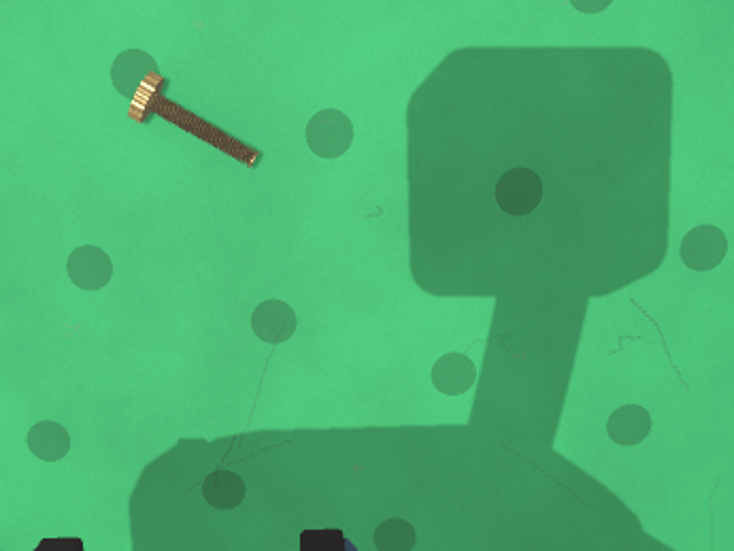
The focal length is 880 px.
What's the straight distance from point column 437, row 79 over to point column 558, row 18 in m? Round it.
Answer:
Around 0.03 m, point to point.
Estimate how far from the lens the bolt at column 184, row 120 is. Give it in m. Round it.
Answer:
0.21 m from the camera.
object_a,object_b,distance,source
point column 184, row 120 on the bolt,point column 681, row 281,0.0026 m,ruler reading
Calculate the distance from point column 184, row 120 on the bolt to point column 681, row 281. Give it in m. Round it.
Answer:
It looks closer to 0.13 m, so I'd double-check that 0.0026 m.
